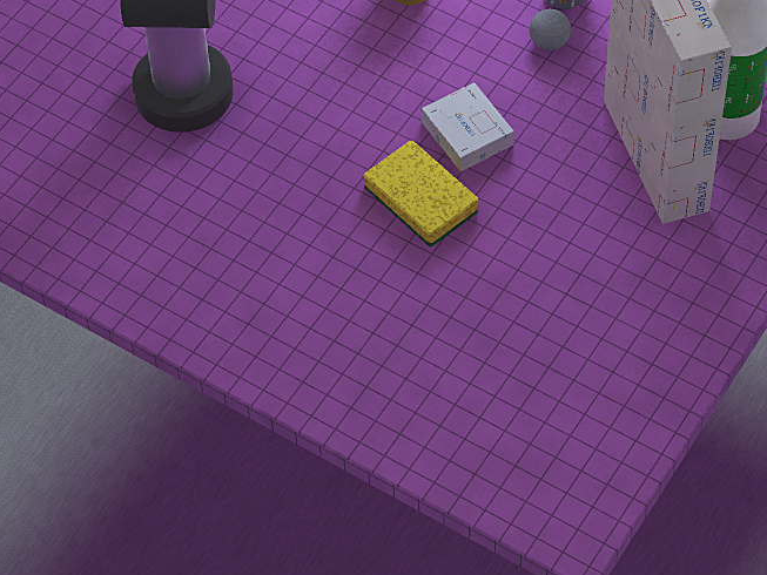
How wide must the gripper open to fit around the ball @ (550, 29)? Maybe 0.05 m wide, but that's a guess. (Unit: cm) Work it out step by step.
Distance ≈ 286.3 cm
Endpoints: (529, 29), (570, 29)
Span in the image = 570 - 529 = 41 px
Focal length ≈ 2470 px
True span = distance · span in the image / focal length = 286.3 · 41 / 2470 = 4.8 cm
